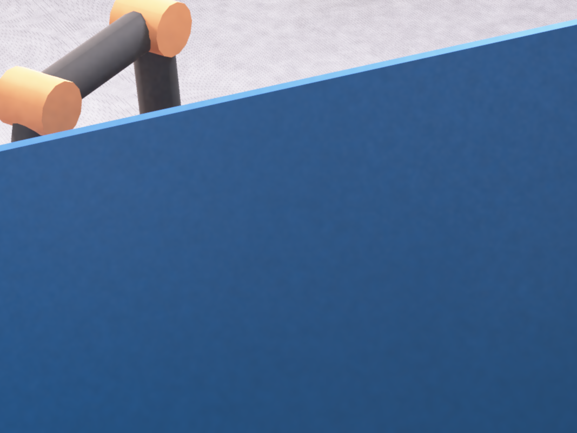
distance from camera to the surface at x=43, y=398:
297 centimeters
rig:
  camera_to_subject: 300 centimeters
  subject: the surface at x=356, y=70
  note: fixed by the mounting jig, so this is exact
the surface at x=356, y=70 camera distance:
300 centimeters
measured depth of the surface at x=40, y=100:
302 centimeters
